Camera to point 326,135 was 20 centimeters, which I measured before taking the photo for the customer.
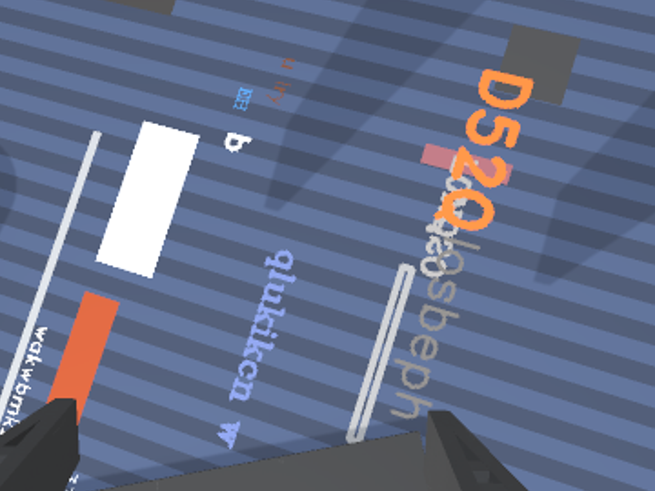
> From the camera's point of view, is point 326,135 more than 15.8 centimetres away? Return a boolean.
true
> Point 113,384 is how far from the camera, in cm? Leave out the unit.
19.5
